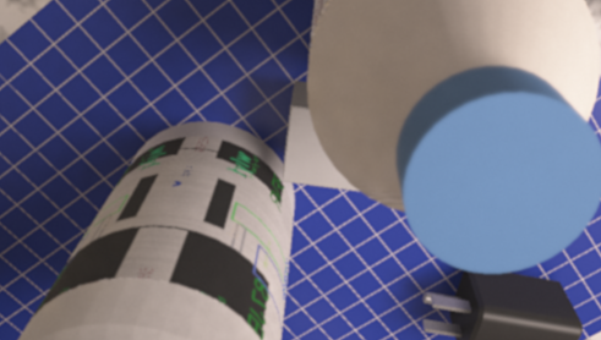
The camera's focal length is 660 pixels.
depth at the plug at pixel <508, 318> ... 0.248 m
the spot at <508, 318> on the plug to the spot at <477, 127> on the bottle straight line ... 0.178 m
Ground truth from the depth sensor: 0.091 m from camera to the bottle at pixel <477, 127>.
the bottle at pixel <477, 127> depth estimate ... 0.091 m
